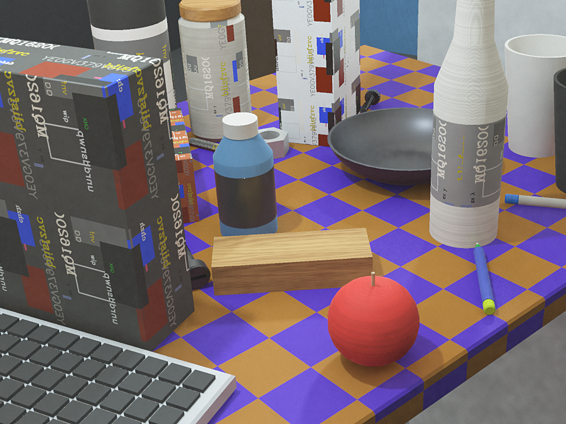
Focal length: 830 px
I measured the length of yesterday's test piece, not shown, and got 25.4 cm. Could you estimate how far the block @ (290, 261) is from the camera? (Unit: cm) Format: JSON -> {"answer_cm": 66}
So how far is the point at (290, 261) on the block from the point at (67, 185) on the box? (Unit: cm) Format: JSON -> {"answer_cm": 18.5}
